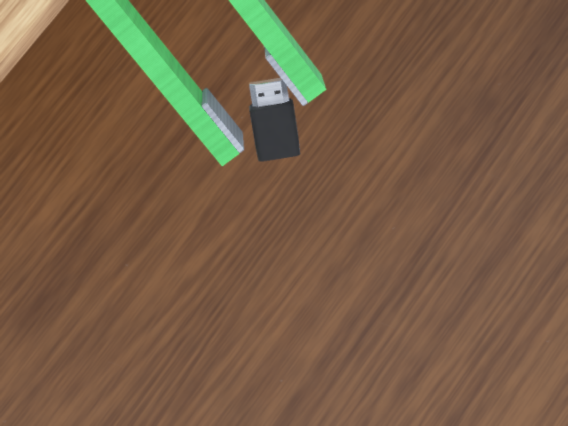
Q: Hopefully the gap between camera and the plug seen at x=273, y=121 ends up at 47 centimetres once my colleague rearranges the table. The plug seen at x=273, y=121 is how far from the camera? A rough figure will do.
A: about 48 centimetres
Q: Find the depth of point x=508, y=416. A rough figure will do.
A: about 144 centimetres
